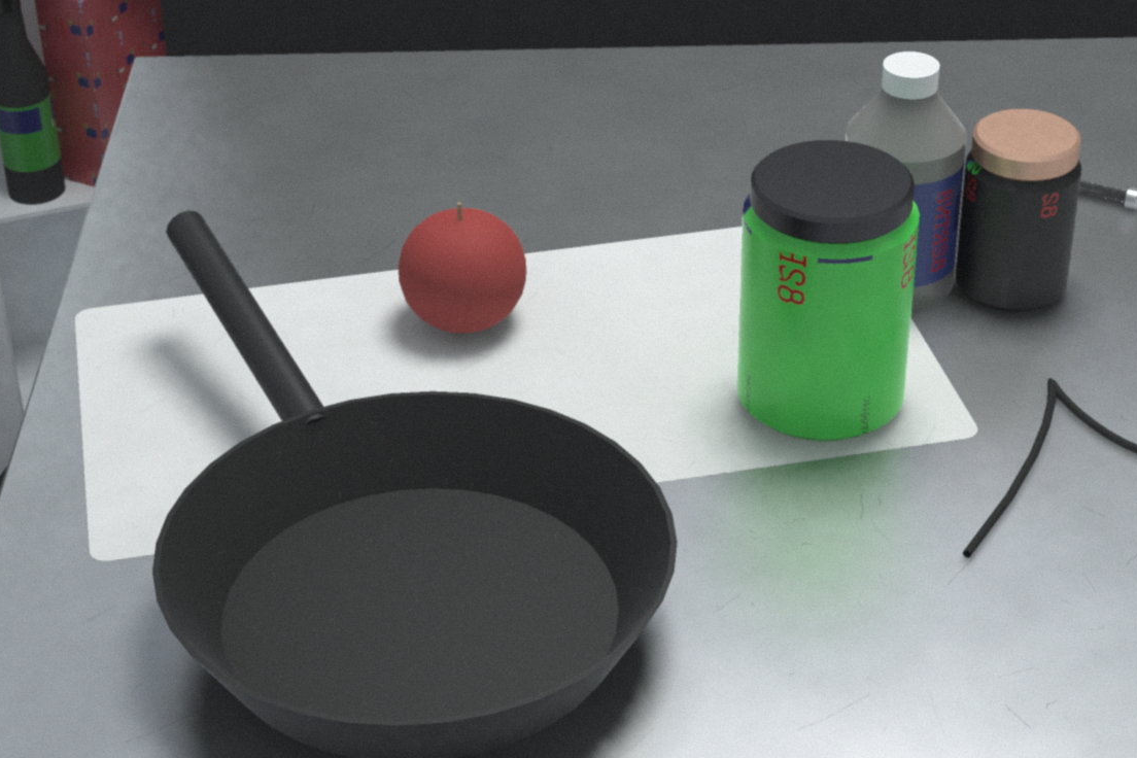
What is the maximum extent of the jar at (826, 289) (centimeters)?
15.3
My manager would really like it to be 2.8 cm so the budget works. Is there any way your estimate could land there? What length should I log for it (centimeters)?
15.3
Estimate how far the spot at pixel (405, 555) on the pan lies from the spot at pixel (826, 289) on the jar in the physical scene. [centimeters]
24.3
